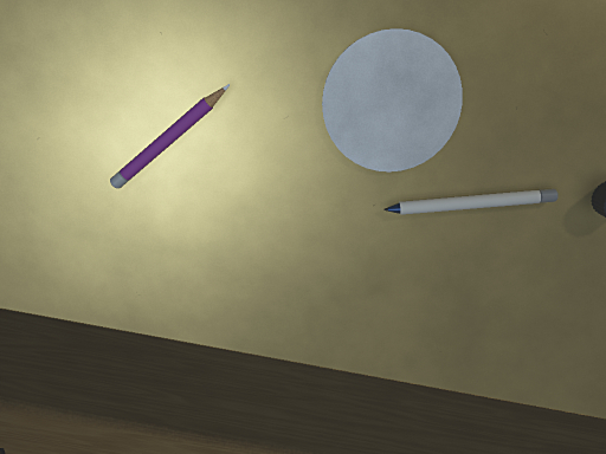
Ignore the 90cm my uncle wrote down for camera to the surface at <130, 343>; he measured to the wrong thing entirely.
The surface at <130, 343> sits 88cm from the camera.
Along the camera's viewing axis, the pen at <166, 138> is 36cm out.
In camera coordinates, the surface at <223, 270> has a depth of 41cm.
